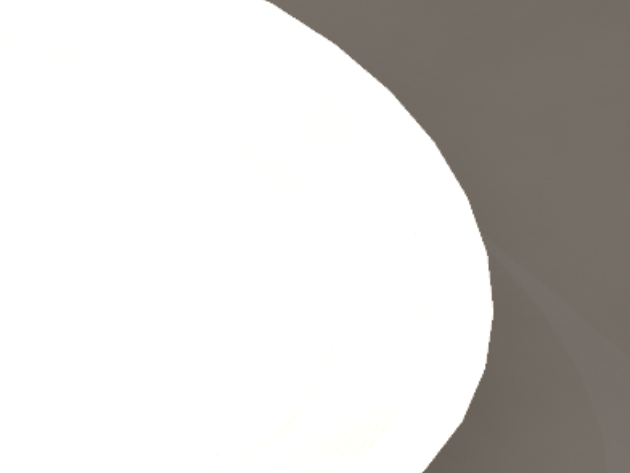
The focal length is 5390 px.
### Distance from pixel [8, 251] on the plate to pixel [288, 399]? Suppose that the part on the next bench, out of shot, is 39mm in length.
I get 68mm.

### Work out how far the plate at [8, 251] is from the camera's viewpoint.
Close to 1101mm.

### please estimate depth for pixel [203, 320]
1097mm, roughly.

